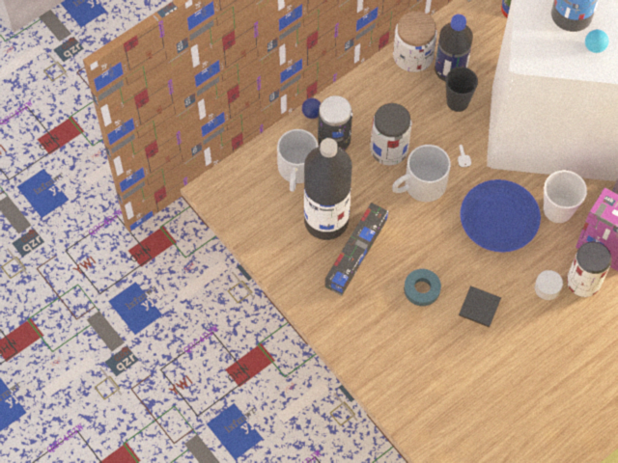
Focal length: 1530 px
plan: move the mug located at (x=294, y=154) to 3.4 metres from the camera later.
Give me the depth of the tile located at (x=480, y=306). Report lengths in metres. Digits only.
2.91
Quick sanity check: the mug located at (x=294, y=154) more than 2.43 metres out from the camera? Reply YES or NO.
YES
